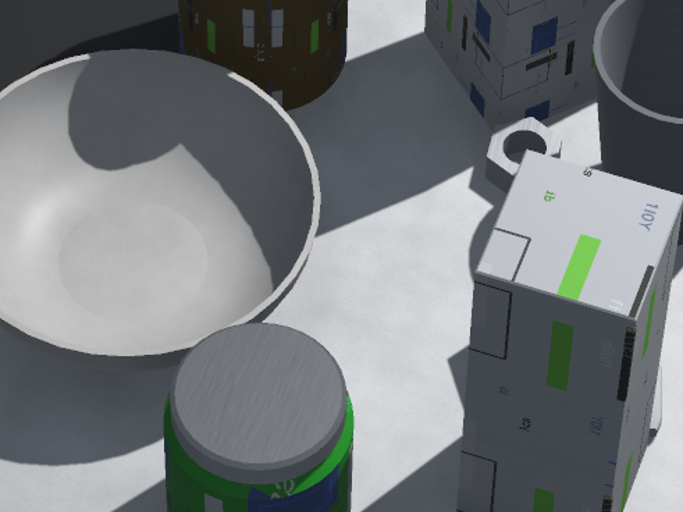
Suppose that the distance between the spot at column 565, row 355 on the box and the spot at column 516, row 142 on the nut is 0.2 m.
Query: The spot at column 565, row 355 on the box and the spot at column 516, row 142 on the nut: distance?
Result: From what you told me, 0.2 m.
